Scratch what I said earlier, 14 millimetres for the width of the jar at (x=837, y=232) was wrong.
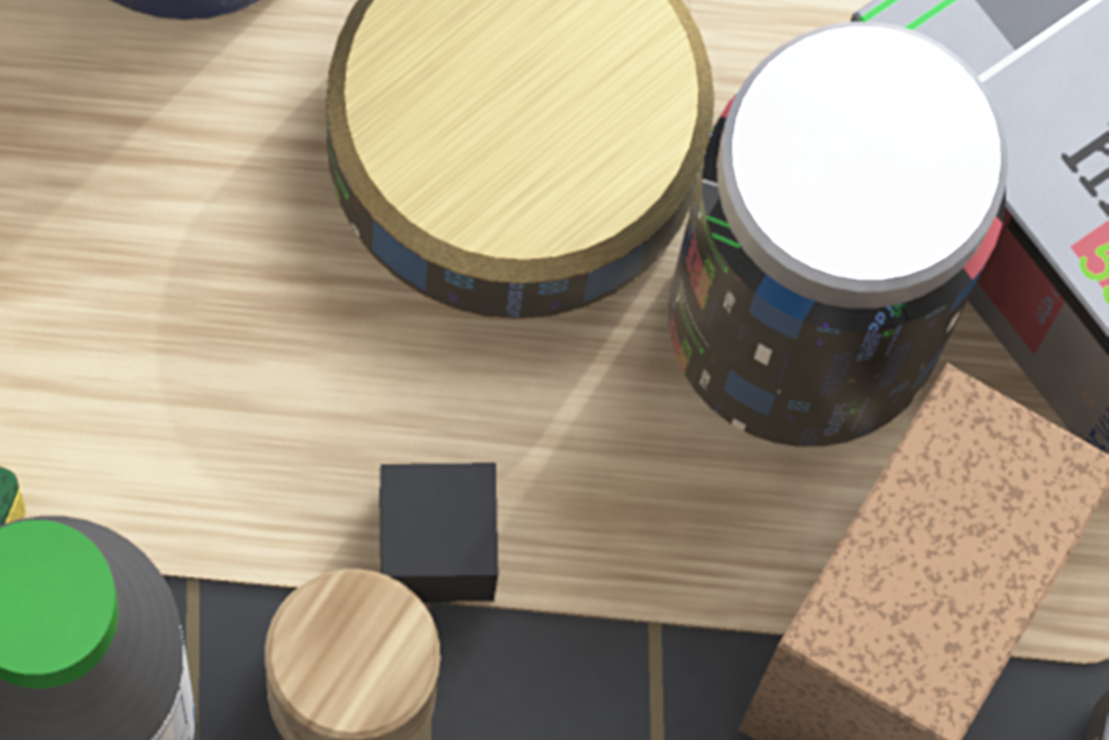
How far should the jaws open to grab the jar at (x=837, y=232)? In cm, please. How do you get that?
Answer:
Depth ≈ 82.4 cm
Opposite edges: (696, 187), (975, 280)
Size in the image = √((975 - 696)² + (280 - 187)²) = 294 px
Focal length ≈ 4100 px
True size = depth × size in the image / focal length = 82.4 × 294 / 4100 = 5.9 cm
